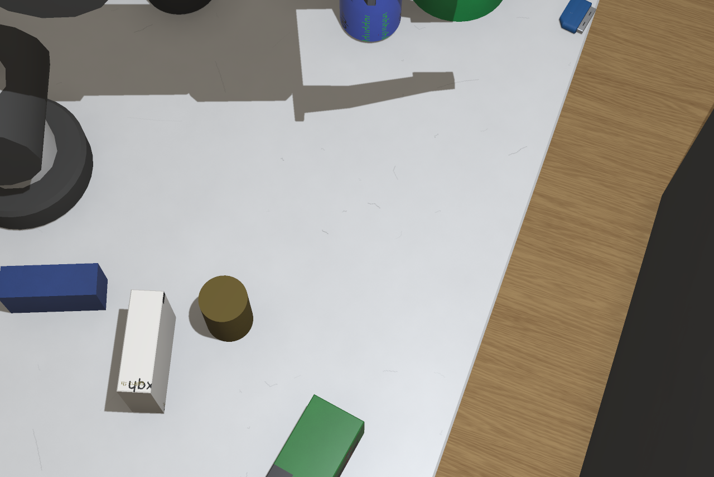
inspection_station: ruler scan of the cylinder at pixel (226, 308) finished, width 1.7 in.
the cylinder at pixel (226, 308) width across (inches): 1.7
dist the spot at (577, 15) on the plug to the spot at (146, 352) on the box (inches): 22.8
